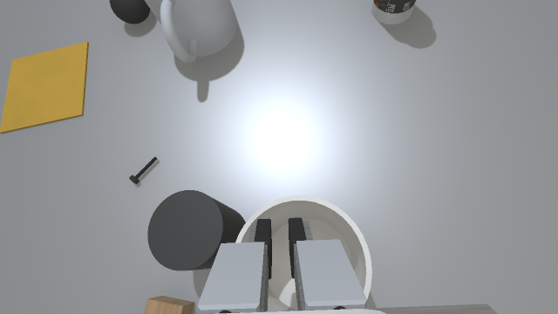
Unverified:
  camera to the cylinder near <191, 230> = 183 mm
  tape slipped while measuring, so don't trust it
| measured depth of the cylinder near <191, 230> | 202 mm. |
